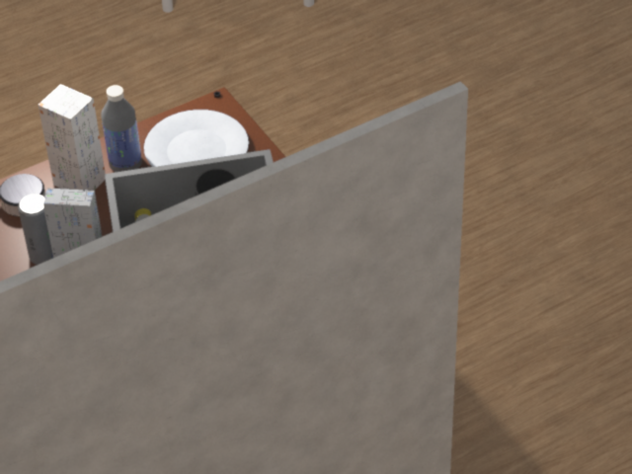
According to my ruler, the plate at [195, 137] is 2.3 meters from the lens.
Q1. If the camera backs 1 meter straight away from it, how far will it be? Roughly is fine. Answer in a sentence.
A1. That would be 3.3 meters.

